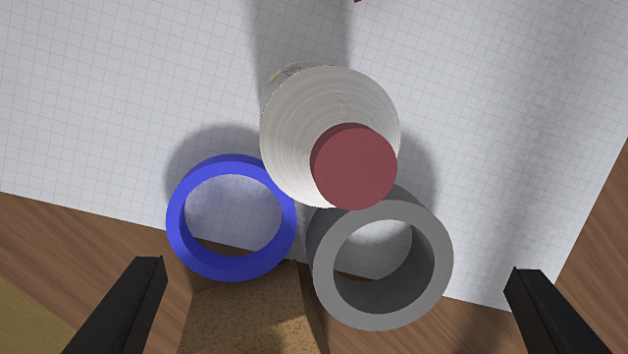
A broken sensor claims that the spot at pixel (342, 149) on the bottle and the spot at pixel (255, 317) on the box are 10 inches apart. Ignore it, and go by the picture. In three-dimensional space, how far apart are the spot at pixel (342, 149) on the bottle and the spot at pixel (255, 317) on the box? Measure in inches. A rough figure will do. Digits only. 7
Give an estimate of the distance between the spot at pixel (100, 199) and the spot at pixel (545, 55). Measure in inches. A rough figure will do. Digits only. 14
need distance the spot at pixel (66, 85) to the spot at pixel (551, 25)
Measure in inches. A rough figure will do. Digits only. 14
